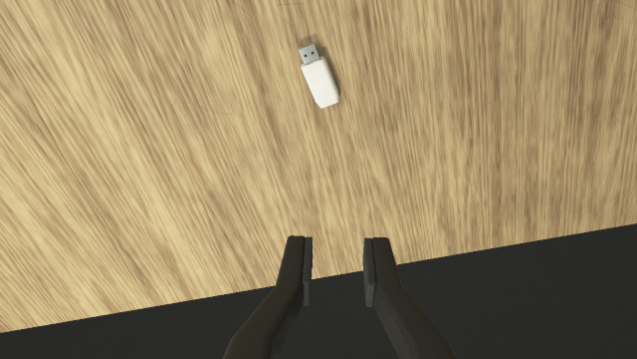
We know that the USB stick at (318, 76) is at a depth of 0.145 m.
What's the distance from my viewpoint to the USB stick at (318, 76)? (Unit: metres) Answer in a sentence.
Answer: Measured from the camera, the USB stick at (318, 76) is 0.145 meters away.
